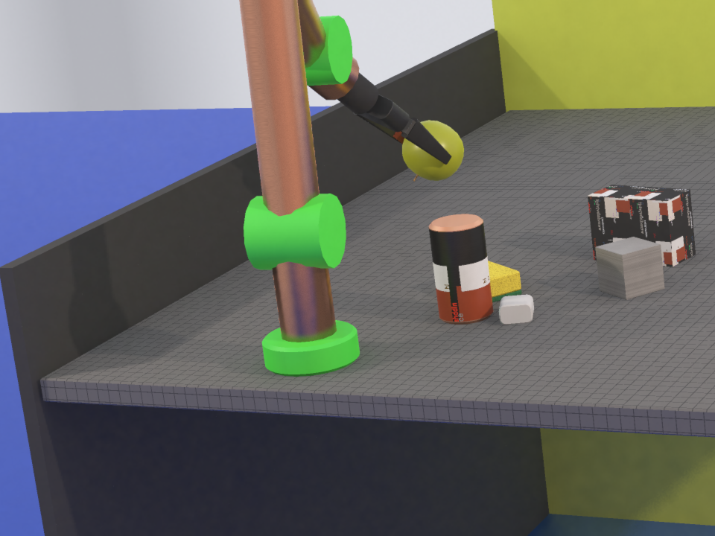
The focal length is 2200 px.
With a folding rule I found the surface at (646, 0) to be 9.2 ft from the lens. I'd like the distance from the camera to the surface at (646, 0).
9.2 ft
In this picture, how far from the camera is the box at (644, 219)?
approximately 7 ft
